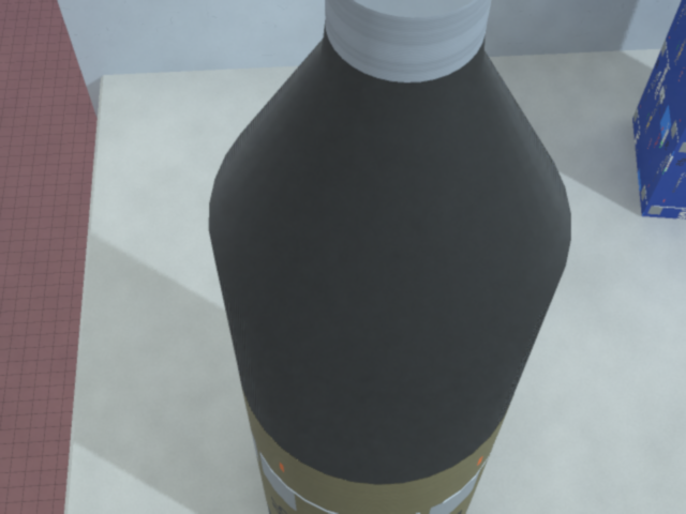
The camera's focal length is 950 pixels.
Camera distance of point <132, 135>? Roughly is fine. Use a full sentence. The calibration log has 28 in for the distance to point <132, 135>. The z-distance from the camera to point <132, 135> is 28 in.
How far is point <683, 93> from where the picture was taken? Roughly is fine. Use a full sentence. The distance from the camera to point <683, 93> is 24 in.
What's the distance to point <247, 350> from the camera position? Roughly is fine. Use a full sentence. Point <247, 350> sits 13 in from the camera.
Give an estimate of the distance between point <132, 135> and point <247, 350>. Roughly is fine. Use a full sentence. Going straight from point <132, 135> to point <247, 350> covers 17 in.
